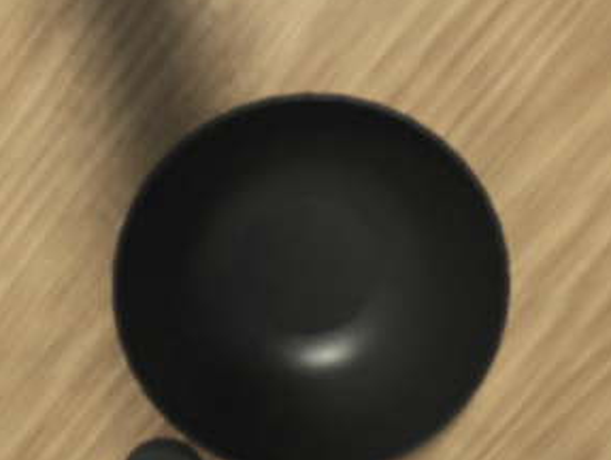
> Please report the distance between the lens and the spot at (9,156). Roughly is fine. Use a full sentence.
Along the camera's viewing axis, the spot at (9,156) is 44 centimetres out.
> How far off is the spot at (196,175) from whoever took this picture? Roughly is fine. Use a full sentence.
The camera depth at the spot at (196,175) is 42 centimetres.
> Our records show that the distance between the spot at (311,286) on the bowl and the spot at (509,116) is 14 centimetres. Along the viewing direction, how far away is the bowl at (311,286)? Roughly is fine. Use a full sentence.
In camera coordinates, the bowl at (311,286) has a depth of 46 centimetres.
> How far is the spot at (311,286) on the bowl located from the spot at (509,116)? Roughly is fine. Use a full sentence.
In the real scene, the spot at (311,286) on the bowl and the spot at (509,116) are separated by 14 centimetres, point to point.
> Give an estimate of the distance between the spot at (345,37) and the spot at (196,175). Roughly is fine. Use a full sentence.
The distance from the spot at (345,37) to the spot at (196,175) is 11 centimetres.
